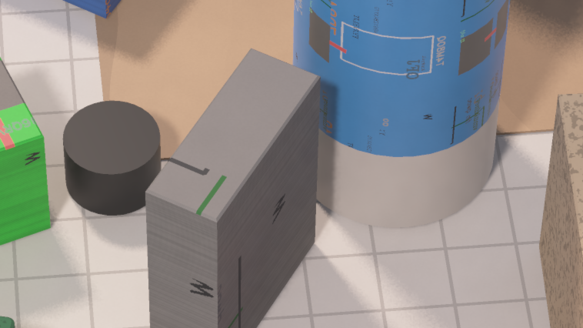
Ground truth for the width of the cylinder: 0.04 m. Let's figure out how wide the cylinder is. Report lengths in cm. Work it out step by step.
Physical size ~ 4.0 cm, as given
So the width is 4.0 cm.
